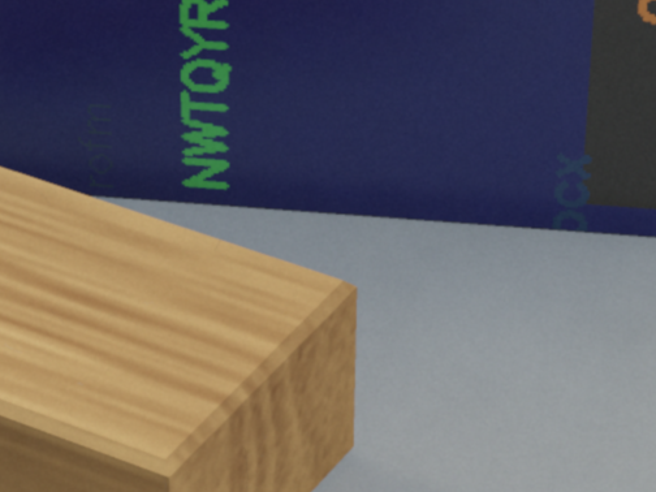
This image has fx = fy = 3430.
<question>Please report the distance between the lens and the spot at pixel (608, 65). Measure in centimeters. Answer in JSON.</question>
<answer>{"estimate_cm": 44}</answer>
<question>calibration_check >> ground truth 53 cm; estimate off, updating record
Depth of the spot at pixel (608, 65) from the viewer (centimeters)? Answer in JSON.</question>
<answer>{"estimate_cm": 53}</answer>
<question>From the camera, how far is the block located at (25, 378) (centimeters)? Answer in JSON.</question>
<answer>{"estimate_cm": 46.2}</answer>
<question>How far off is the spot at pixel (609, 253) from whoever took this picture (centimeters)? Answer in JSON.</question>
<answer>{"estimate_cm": 54.4}</answer>
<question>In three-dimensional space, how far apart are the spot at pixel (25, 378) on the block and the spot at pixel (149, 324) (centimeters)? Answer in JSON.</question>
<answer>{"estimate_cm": 2.1}</answer>
